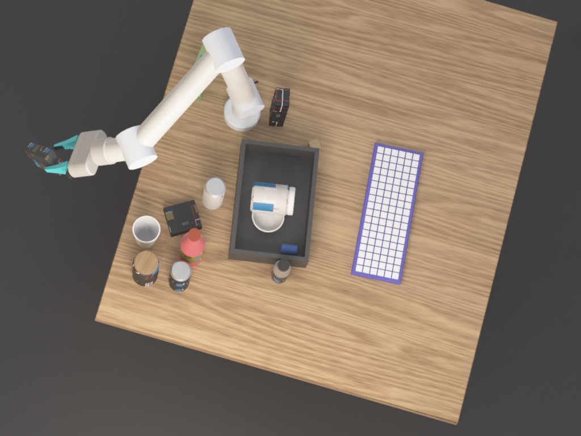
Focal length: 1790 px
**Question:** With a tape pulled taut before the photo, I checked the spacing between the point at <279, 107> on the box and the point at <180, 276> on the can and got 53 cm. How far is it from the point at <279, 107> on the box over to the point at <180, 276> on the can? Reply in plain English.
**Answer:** Going straight from the point at <279, 107> on the box to the point at <180, 276> on the can covers 53 cm.

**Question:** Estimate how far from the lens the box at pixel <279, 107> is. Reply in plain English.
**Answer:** The depth at the box at pixel <279, 107> is 479 cm.

